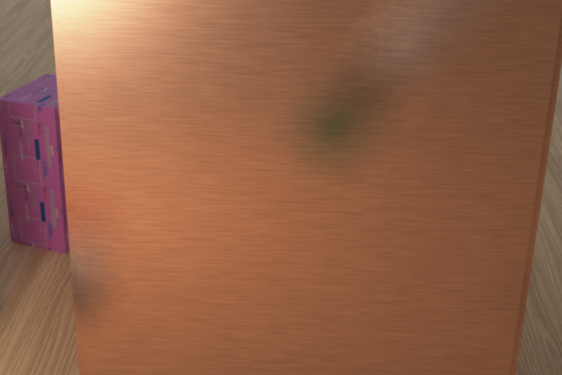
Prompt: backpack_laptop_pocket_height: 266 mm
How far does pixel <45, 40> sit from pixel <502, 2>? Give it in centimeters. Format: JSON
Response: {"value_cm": 127.7}

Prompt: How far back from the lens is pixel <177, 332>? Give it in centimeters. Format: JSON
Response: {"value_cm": 70.5}

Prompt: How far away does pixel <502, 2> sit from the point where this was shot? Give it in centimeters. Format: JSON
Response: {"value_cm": 59.9}

